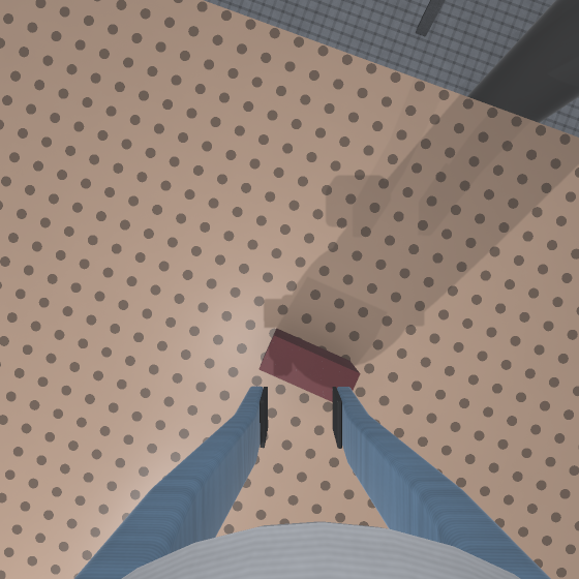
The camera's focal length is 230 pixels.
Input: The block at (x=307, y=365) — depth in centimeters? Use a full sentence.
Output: The block at (x=307, y=365) sits 16.5 cm from the camera.
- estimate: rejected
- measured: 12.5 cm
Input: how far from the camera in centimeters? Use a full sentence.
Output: The camera is separated from the block at (x=307, y=365) by 12.5 cm.
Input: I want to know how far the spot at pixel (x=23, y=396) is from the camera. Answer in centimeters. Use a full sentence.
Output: The camera depth at the spot at pixel (x=23, y=396) is 14.8 cm.
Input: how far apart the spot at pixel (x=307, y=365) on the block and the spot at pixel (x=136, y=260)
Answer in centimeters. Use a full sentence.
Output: The direct distance between the spot at pixel (x=307, y=365) on the block and the spot at pixel (x=136, y=260) works out to 12.3 cm.
